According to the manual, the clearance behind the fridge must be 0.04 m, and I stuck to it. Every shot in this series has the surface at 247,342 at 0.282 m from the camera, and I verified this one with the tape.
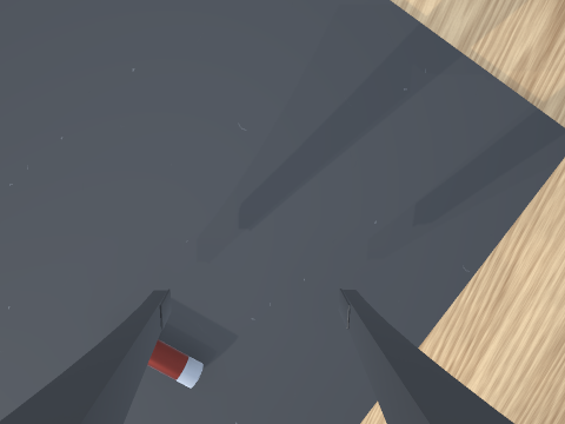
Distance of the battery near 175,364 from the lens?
0.261 m.
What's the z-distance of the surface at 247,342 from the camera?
It's 0.282 m.
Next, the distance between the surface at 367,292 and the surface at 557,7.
0.238 m
